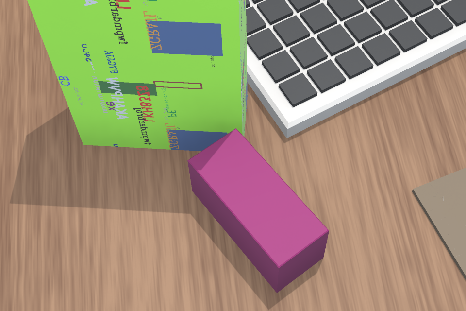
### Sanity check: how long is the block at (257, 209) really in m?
0.08

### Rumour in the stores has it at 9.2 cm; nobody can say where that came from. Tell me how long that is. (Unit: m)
0.08

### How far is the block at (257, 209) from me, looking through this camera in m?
0.371

